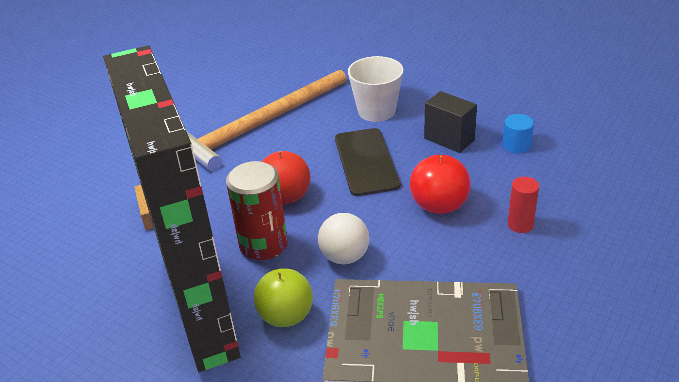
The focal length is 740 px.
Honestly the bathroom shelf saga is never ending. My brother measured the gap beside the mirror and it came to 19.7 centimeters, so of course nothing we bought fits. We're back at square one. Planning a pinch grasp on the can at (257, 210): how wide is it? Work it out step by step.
Depth ≈ 94.5 cm
Opposite edges: (232, 214), (282, 207)
Apparent size = √((282 − 232)² + (214 − 207)²) = 50 px
Actual size = depth × apparent size ÷ focal length = 94.5 × 50 ÷ 740 = 6.4 cm
